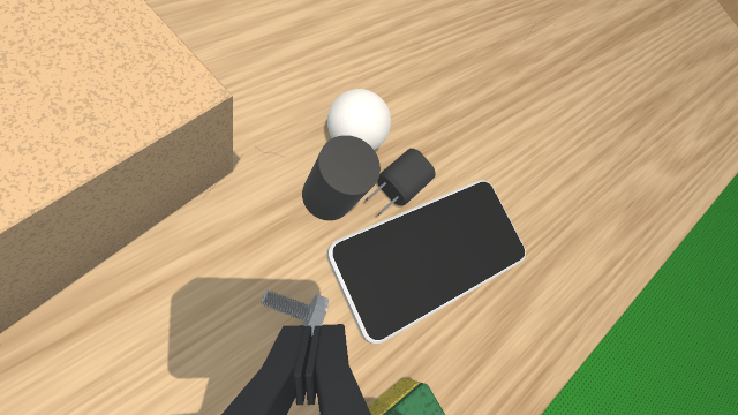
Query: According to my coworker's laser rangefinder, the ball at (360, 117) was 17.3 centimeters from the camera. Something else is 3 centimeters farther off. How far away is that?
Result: Going by the figure you gave, it's 20.3 centimeters.
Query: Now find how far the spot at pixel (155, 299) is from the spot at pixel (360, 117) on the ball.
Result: From the spot at pixel (360, 117) on the ball to the spot at pixel (155, 299) it is 11.5 centimeters.
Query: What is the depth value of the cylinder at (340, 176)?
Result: The cylinder at (340, 176) has a depth from the camera of 15 centimeters.
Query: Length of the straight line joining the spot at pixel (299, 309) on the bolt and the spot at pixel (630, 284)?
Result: The Euclidean distance from the spot at pixel (299, 309) on the bolt to the spot at pixel (630, 284) measures 20.9 centimeters.
